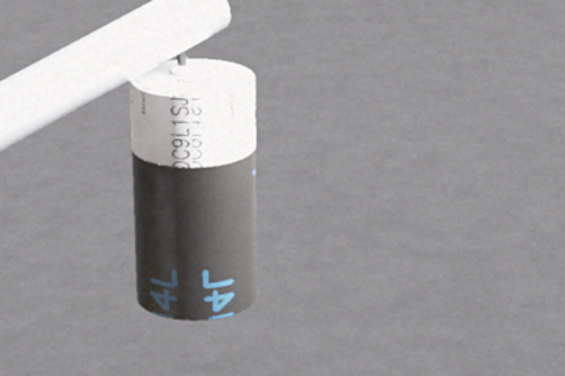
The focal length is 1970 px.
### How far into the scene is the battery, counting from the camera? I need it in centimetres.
Around 40.3 cm

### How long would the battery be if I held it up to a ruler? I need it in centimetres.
Around 5.5 cm

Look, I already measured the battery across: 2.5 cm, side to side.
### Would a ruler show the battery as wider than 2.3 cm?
Yep

